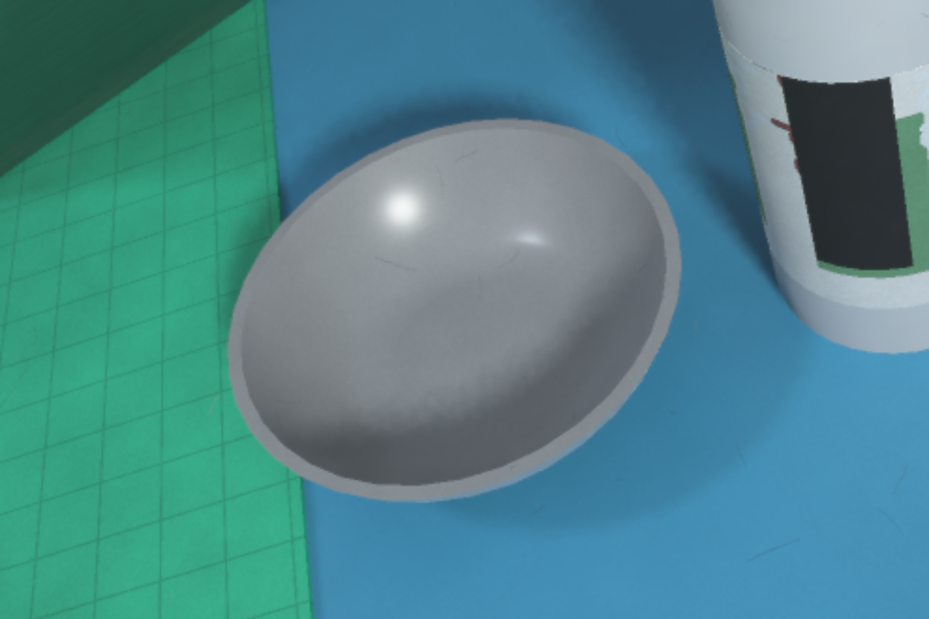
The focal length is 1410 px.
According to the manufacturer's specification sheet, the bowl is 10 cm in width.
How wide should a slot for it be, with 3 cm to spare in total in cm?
Going by the figure you gave, it's 13 cm.

